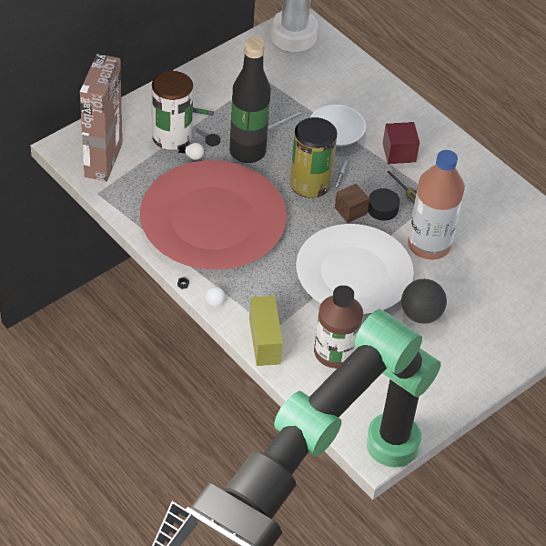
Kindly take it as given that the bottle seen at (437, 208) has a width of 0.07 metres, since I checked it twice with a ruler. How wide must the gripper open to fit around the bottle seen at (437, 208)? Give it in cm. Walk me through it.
True size = 7.0 cm (from the question)
Answer: 7.0 cm
